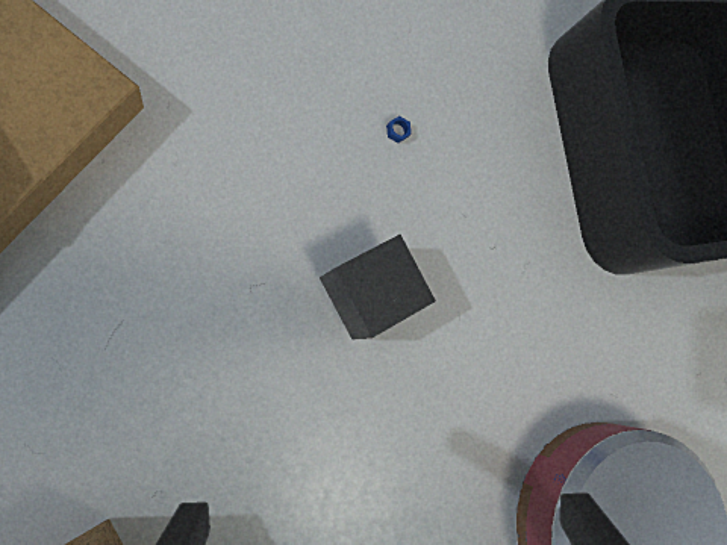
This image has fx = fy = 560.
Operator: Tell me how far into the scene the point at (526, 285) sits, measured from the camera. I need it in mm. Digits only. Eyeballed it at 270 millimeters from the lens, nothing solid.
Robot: 260
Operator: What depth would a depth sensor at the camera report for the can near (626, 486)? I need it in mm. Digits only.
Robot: 221
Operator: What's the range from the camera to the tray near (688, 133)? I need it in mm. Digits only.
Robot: 295
